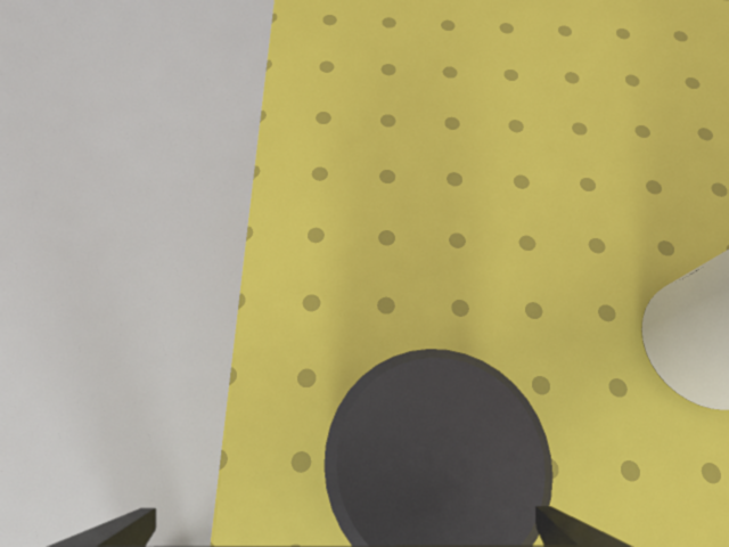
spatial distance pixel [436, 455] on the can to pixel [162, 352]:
92 cm
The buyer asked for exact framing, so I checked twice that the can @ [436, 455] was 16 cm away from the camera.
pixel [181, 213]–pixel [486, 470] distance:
101 cm
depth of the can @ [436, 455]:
16 cm
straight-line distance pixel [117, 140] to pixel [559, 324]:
110 cm
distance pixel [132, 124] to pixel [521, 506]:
120 cm
